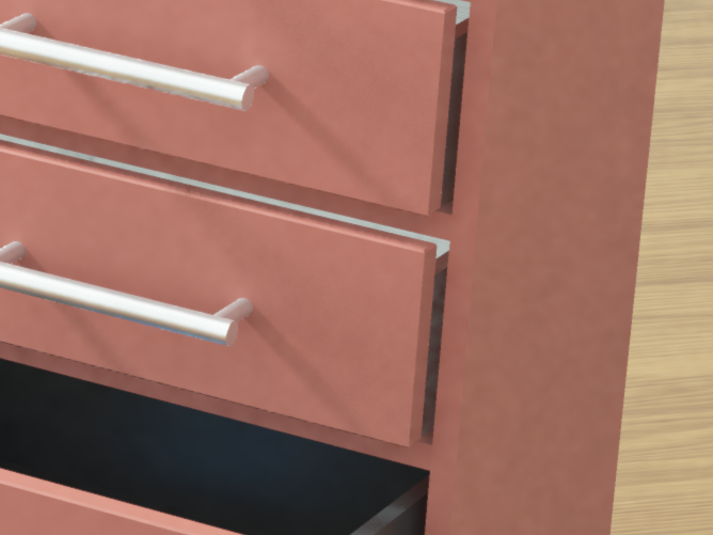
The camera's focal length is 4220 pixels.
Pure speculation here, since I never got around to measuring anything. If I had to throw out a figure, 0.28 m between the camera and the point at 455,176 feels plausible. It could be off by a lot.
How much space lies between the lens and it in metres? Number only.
1.75
